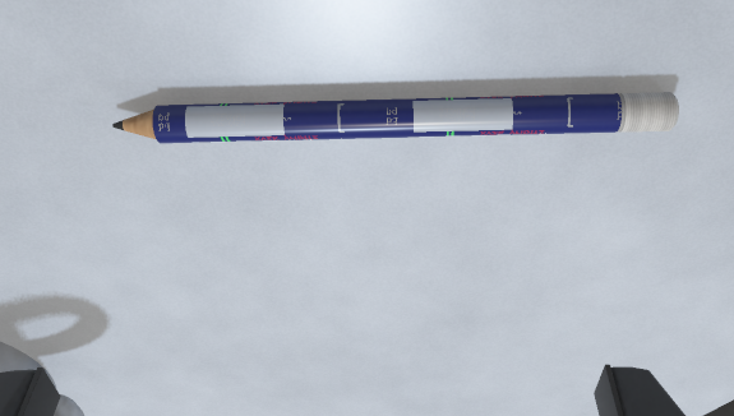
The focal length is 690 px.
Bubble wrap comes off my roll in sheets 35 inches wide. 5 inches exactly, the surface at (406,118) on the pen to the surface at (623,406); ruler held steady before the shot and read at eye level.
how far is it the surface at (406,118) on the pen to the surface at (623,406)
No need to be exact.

5 inches

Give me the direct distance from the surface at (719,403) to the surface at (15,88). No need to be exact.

15 inches

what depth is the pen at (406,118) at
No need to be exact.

9 inches

